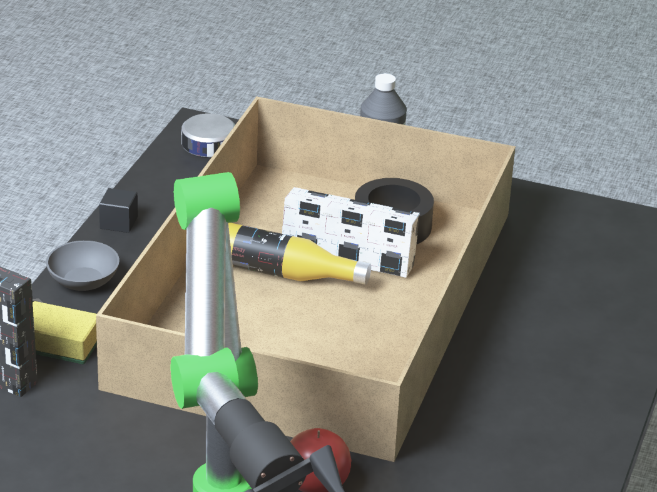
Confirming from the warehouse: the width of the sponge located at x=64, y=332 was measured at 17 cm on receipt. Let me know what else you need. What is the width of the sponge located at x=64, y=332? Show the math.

True size = 17.0 cm (from the question)
There's nothing to calculate: the width is 17.0 cm.
